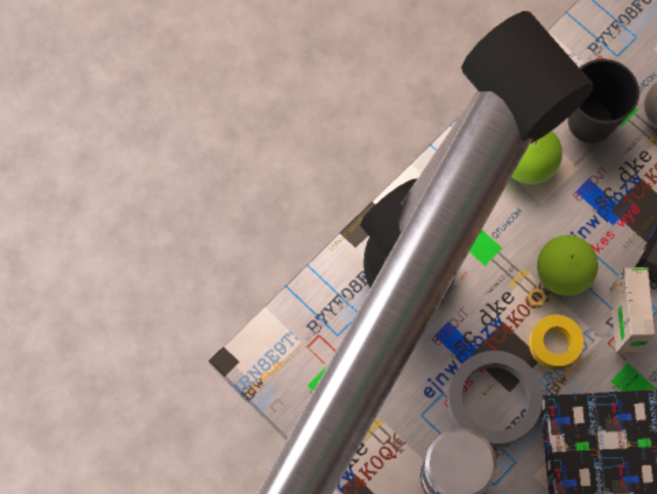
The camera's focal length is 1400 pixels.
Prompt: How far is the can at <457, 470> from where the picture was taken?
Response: 144 centimeters

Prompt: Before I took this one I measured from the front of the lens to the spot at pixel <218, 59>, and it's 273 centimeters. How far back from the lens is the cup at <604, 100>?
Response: 172 centimeters

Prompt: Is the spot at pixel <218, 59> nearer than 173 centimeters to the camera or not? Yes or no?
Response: no

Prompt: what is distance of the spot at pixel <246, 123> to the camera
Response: 269 centimeters

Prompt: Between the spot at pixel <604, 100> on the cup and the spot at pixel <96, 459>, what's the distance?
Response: 123 centimeters

